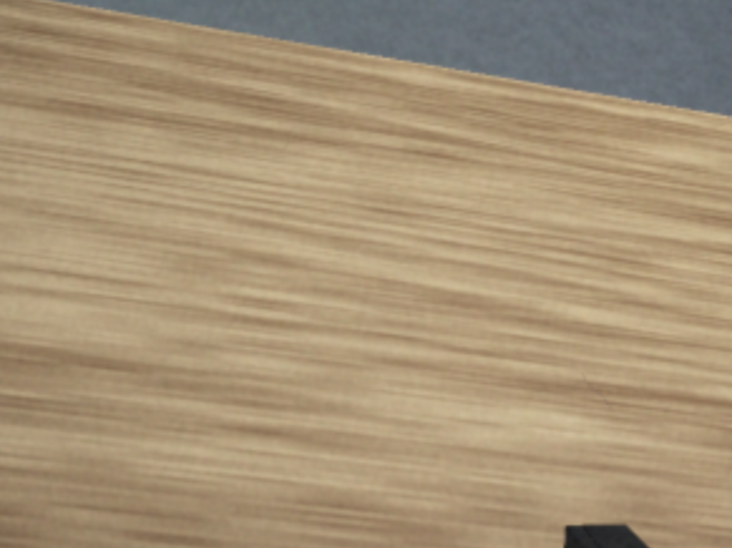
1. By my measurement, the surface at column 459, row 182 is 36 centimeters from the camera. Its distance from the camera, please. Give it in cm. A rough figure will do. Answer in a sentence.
The z-distance from the camera to the surface at column 459, row 182 is 36 centimeters.
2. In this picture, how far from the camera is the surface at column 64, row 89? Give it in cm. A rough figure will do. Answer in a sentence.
The z-distance from the camera to the surface at column 64, row 89 is 33 centimeters.
